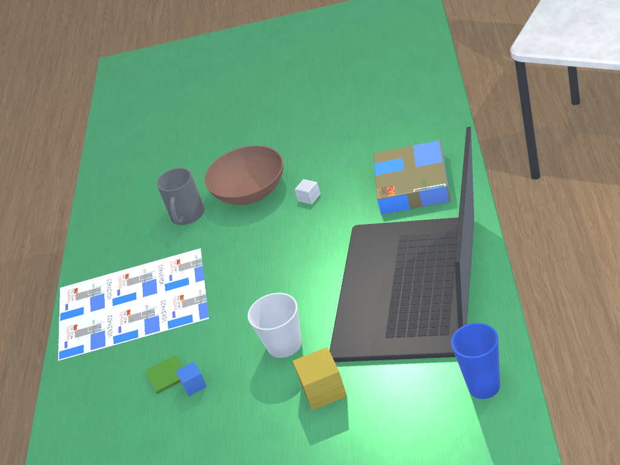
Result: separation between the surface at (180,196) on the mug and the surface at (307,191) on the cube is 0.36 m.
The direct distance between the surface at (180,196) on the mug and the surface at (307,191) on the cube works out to 0.36 m.
